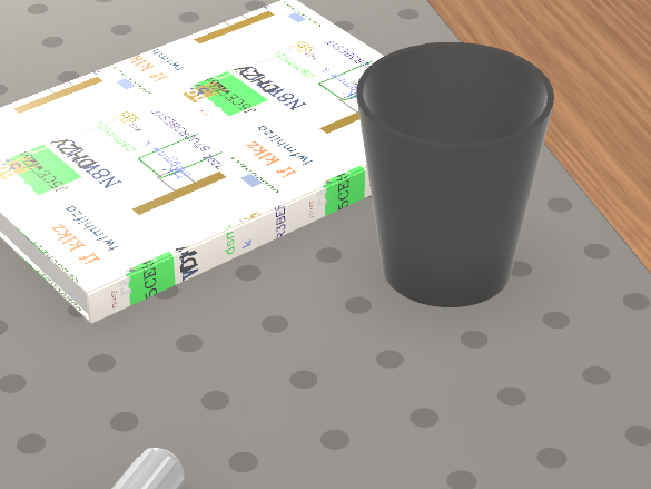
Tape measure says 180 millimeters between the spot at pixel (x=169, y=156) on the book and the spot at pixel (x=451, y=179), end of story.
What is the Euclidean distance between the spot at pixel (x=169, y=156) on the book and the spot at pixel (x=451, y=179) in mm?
180

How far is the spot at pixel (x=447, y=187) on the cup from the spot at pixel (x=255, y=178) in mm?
135

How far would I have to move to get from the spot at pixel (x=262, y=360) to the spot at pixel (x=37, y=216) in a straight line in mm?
138

